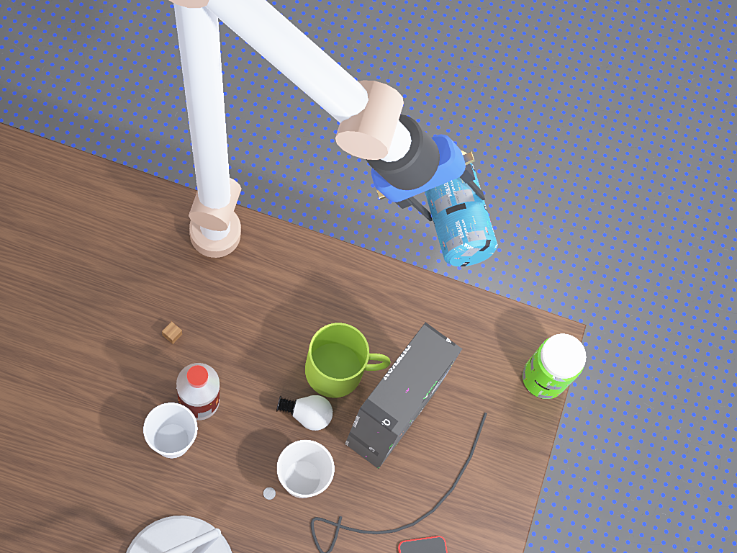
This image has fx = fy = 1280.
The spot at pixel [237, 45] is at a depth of 10 ft.
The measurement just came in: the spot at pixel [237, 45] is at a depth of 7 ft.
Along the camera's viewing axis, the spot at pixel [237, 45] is 7 ft out.
